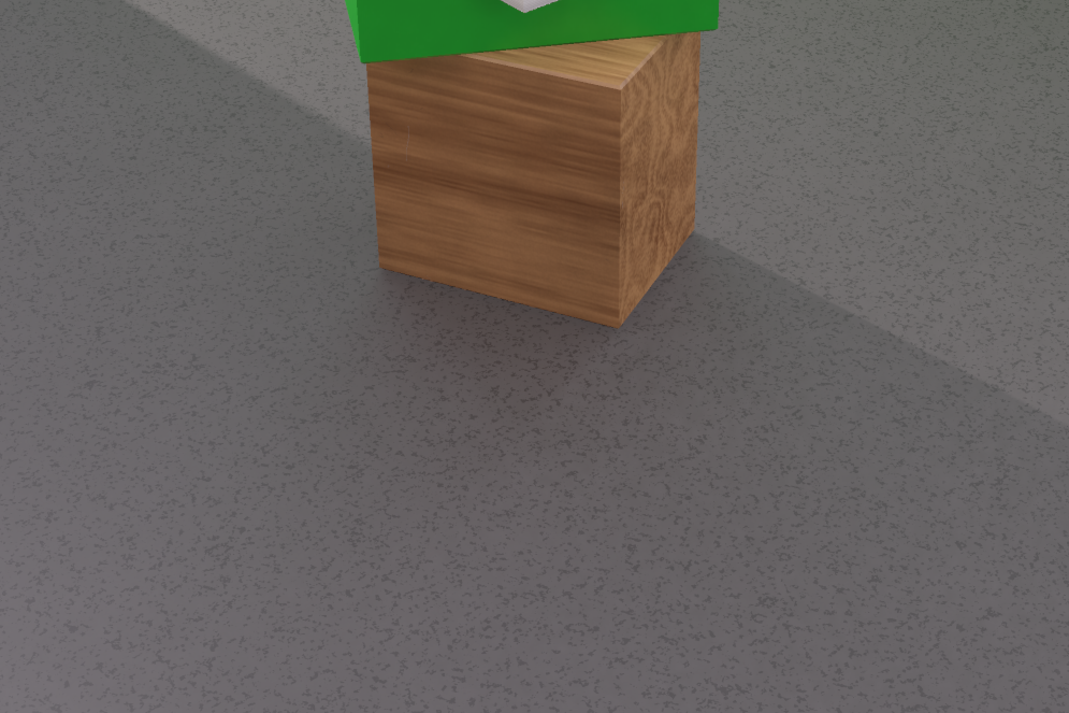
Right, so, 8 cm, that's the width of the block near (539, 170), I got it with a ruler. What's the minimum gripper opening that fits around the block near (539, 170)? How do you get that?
Real size ≈ 8.0 cm (your figure)
So the width is 8.0 cm.
